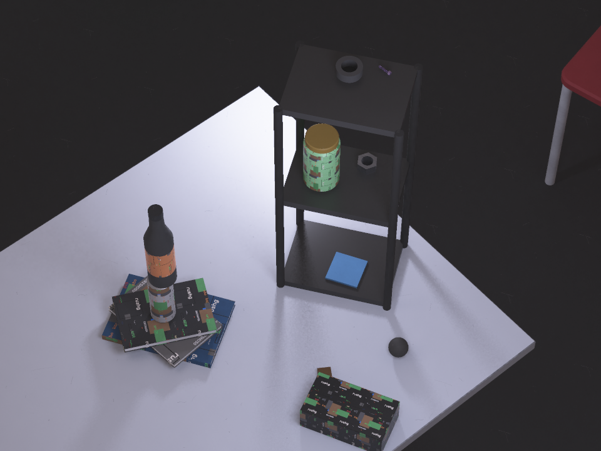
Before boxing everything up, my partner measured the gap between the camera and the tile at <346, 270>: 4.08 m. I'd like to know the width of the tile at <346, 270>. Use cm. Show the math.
Depth ≈ 408.0 cm (as stated)
Opposite edges: (330, 265), (362, 274)
Apparent size = √((362 − 330)² + (274 − 265)²) = 33 px
Focal length ≈ 1790 px
Actual size = depth × apparent size ÷ focal length = 408.0 × 33 ÷ 1790 = 7.5 cm
